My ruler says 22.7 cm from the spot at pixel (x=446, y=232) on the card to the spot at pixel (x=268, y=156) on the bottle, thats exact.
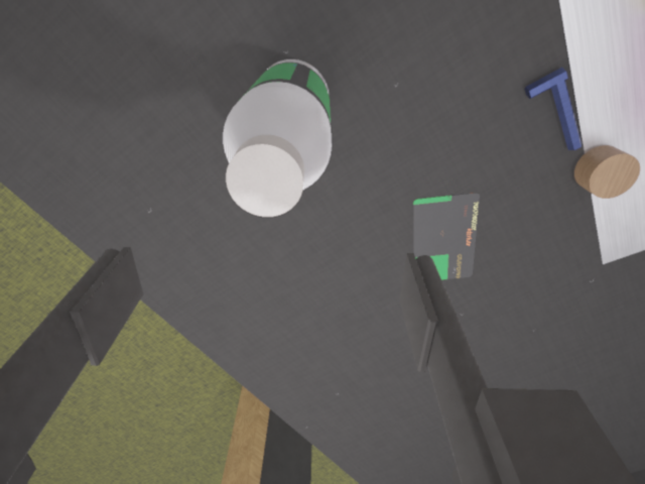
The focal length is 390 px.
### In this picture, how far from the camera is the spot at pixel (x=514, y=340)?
~39.6 cm

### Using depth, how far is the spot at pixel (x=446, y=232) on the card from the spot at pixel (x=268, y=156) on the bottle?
22.7 cm

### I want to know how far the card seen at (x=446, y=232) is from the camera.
~33.1 cm

